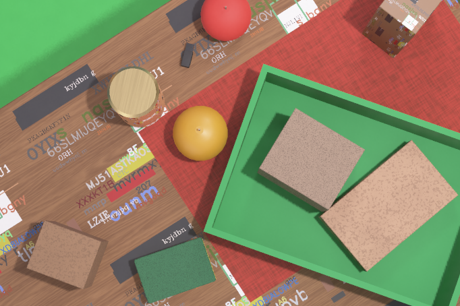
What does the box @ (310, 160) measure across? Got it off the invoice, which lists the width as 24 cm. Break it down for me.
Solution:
Physical span = 24.0 cm, as given
There's nothing to calculate: the width is 24.0 cm.
